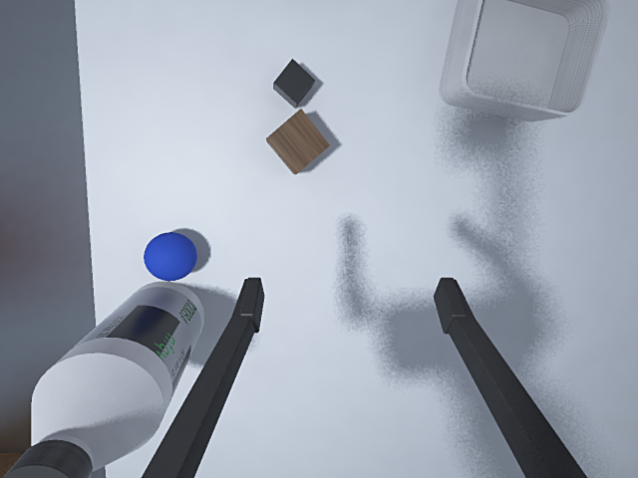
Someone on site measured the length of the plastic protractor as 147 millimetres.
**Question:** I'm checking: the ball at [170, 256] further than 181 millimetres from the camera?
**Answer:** Yes

